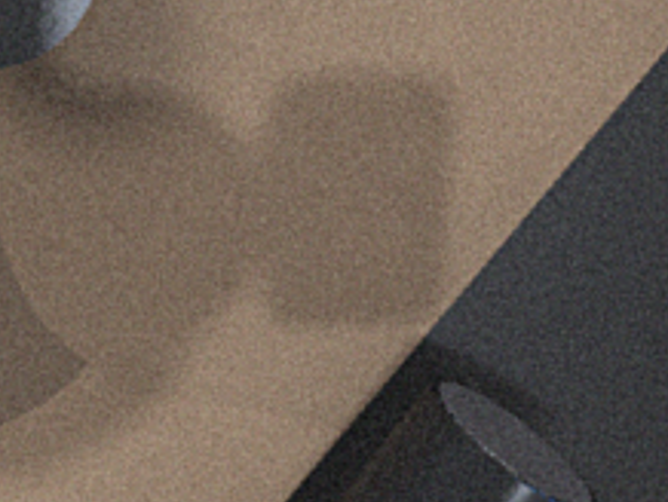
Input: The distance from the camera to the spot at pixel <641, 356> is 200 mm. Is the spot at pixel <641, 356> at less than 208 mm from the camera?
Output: Yes.
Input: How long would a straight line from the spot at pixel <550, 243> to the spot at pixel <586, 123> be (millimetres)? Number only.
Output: 19
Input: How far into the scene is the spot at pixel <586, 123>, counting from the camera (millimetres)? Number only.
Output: 182
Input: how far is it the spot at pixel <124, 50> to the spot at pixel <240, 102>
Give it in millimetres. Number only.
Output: 18
